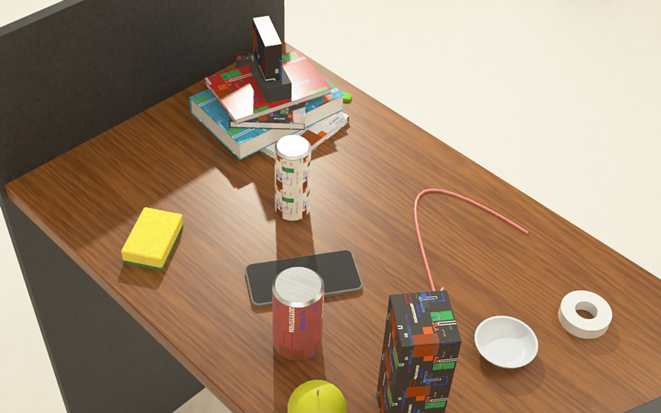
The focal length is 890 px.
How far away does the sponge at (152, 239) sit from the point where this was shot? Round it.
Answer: approx. 130 centimetres
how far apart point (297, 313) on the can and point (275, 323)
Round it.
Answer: approx. 5 centimetres
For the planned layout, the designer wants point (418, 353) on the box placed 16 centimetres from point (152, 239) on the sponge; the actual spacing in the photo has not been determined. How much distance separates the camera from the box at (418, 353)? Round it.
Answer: approx. 98 centimetres
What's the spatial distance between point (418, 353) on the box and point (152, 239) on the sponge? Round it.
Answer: approx. 49 centimetres
